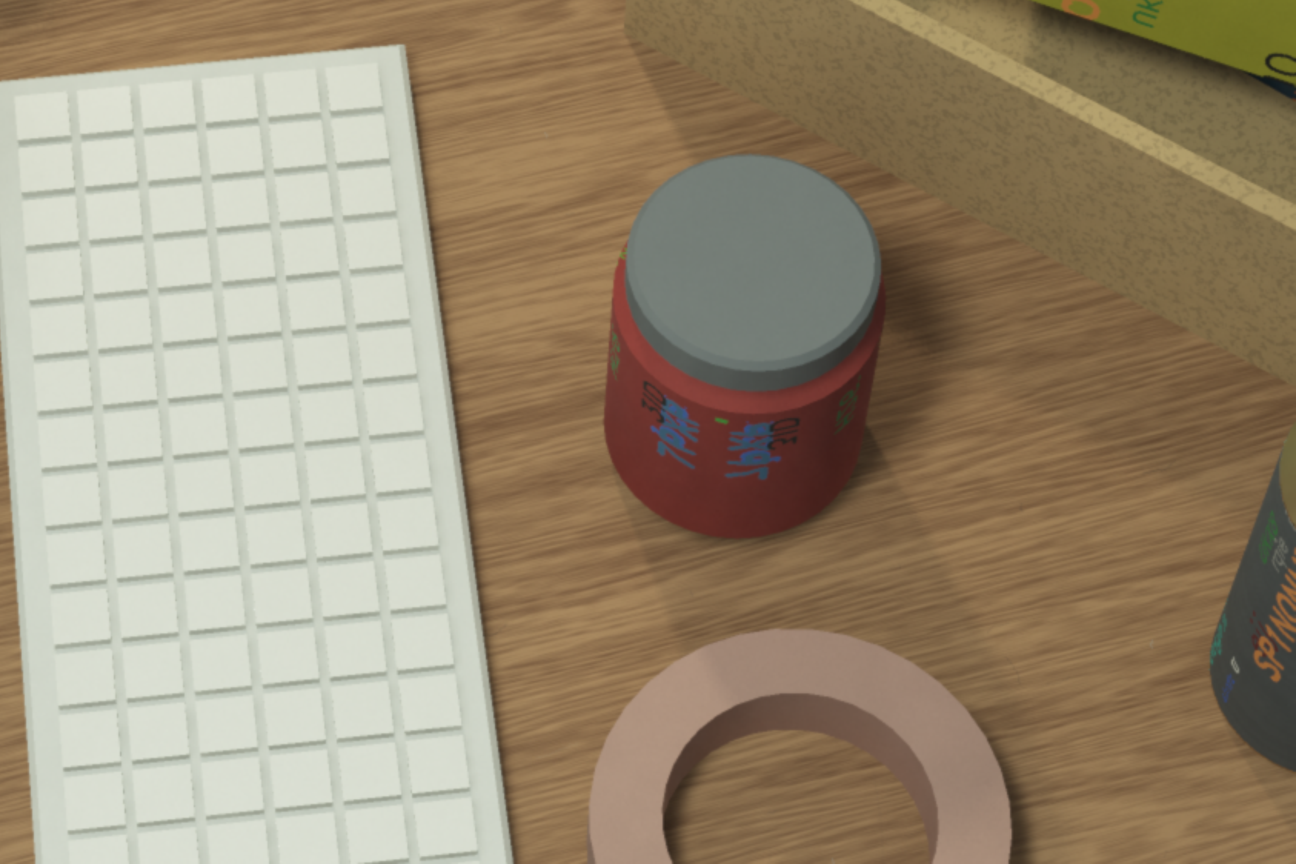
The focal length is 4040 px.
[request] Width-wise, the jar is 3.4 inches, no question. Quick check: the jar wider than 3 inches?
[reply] yep
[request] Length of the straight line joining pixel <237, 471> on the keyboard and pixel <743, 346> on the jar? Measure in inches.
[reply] roughly 7.5 inches
